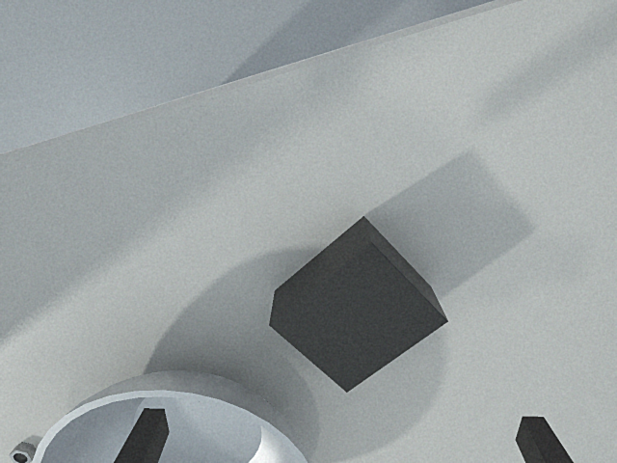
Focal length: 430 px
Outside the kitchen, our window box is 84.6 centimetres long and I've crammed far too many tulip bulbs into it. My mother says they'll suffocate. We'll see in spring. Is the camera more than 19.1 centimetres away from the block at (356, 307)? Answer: No.
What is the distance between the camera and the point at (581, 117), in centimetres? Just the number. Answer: 15.1
